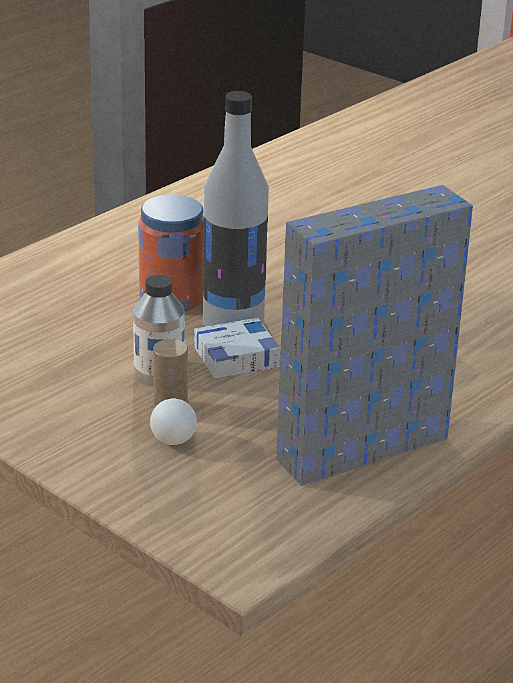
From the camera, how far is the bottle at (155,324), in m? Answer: 1.83 m.
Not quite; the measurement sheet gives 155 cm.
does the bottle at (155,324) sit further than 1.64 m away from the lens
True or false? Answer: False.
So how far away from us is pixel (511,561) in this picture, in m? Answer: 2.58 m.
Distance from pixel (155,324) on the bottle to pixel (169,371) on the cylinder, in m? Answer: 0.06 m.
